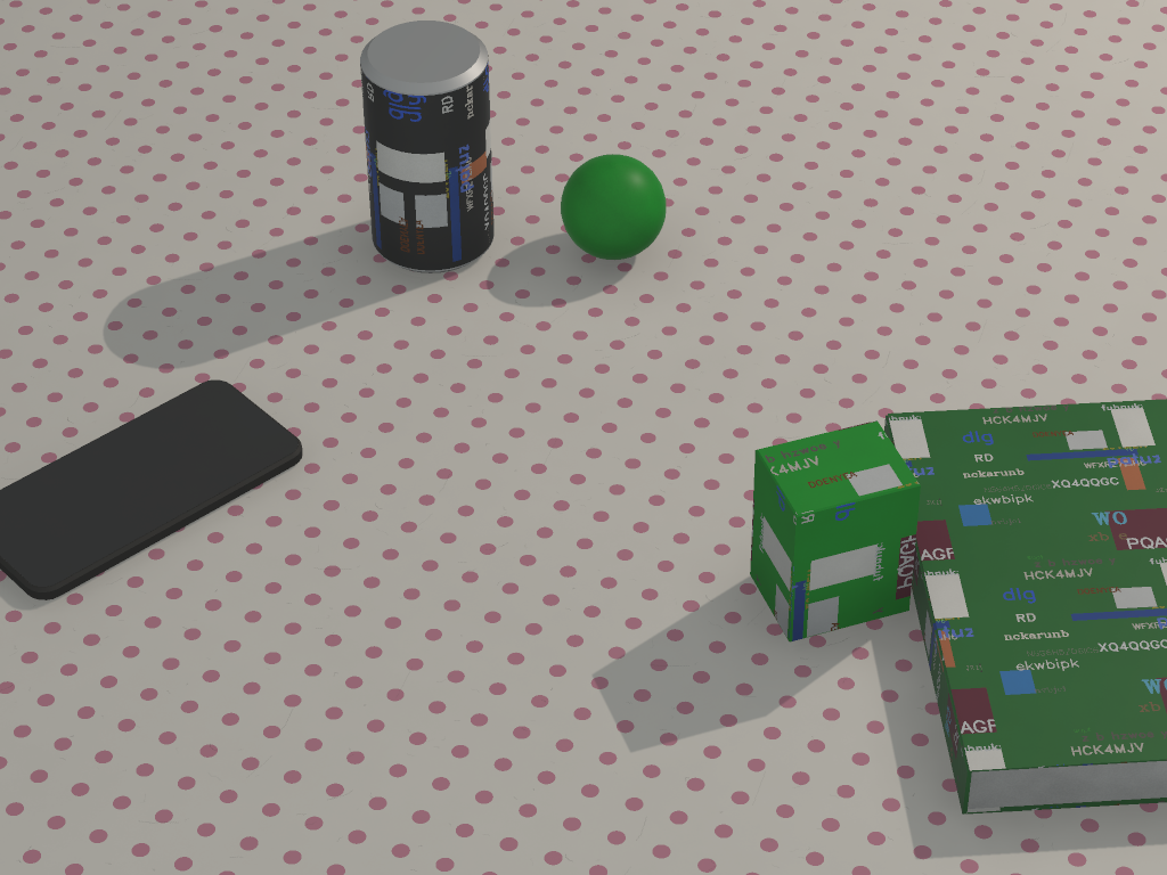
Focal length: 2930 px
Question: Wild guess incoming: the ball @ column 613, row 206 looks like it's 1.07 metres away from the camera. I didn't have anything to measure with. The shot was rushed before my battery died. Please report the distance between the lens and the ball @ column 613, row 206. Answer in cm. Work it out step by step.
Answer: Actual span ~ 5.5 cm
Endpoints: (561, 206), (666, 206)
Span in pixels = 666 - 561 = 105 px
Depth = focal length * actual span / span in pixels = 2930 * 5.5 / 105 = 153.5 cm
